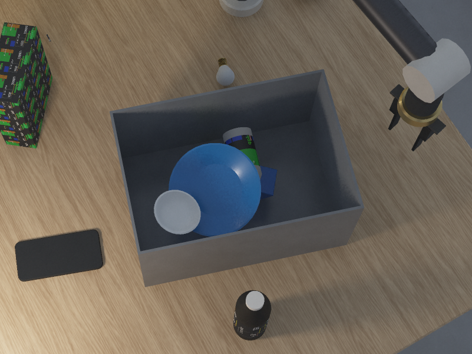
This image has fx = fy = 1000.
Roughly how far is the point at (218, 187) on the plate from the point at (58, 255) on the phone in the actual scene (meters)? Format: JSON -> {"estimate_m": 0.34}
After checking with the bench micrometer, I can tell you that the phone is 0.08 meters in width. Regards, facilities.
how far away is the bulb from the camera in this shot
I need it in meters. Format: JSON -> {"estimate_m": 2.08}
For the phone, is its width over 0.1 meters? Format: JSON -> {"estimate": false}
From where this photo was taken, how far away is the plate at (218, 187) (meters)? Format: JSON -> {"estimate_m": 1.86}
